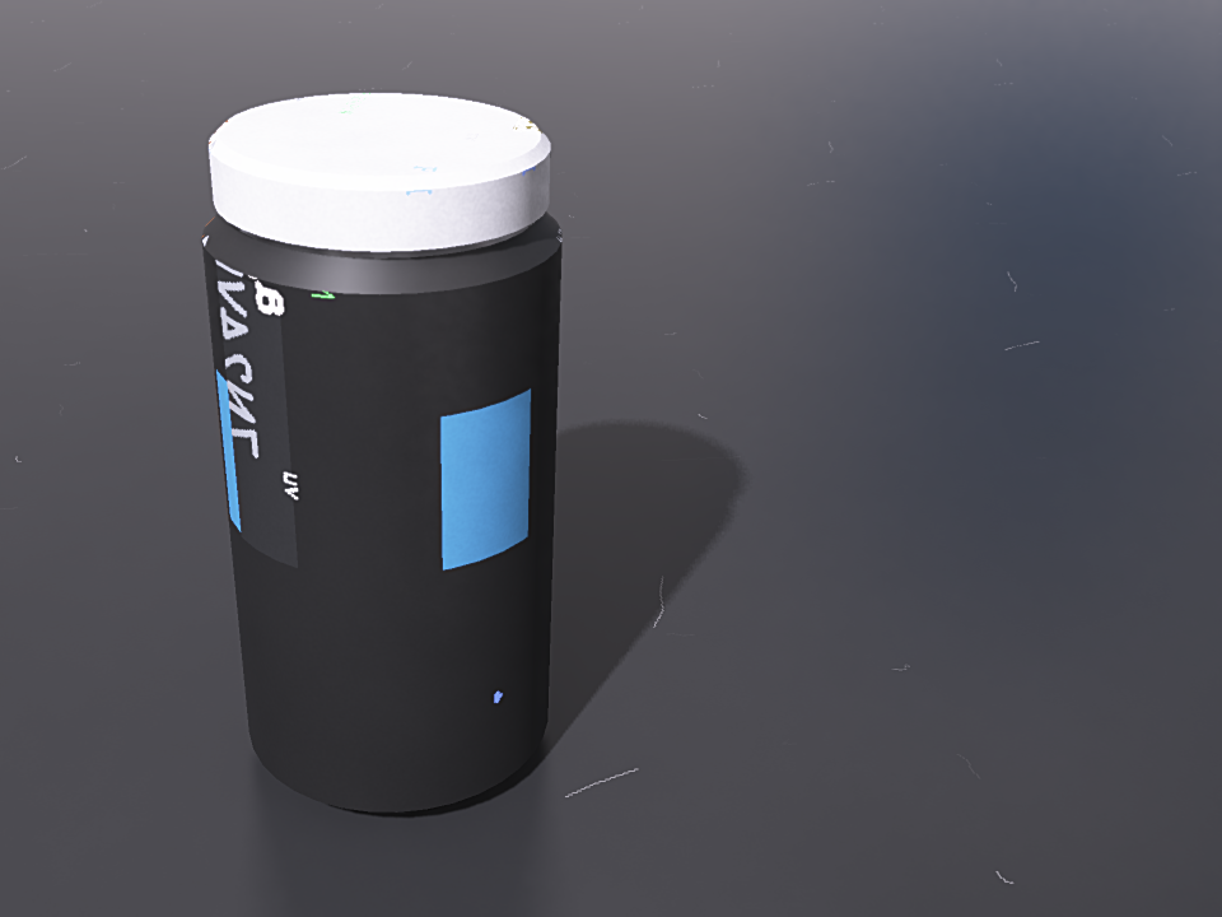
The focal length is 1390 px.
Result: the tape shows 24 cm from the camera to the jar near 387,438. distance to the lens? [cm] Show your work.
Distance from the camera: about 24.0 cm, as given
So the depth is 24.0 cm.
